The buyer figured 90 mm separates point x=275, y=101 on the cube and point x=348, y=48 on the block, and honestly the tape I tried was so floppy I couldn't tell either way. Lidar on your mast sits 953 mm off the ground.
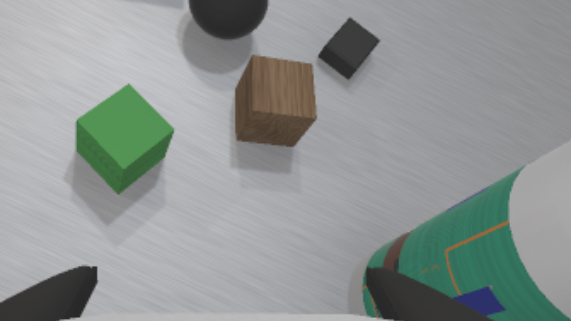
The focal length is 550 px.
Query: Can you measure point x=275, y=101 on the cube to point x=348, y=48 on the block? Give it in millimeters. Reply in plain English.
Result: About 76 mm, straight-line.
